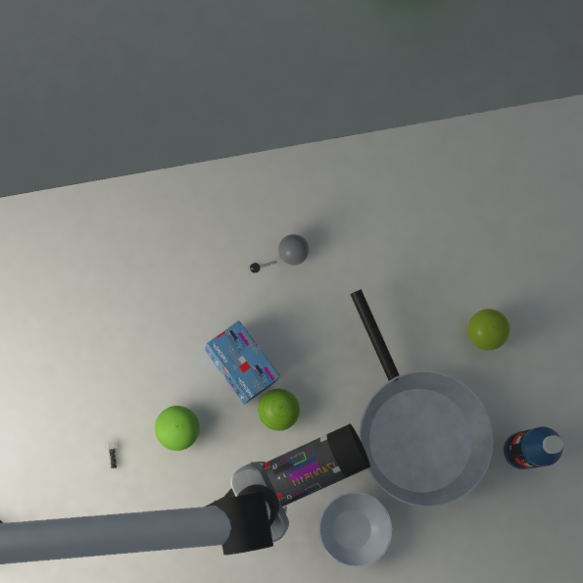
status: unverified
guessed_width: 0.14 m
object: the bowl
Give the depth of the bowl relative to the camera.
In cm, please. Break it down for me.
Real size: about 12.7 cm
Endpoints: (318, 529), (391, 529)
Apparent size = 391 - 318 = 73 px
Focal length: about 1060 px
Distance from the camera = focal length * real size / apparent size = 1060 * 12.7 / 73 = 184.4 cm
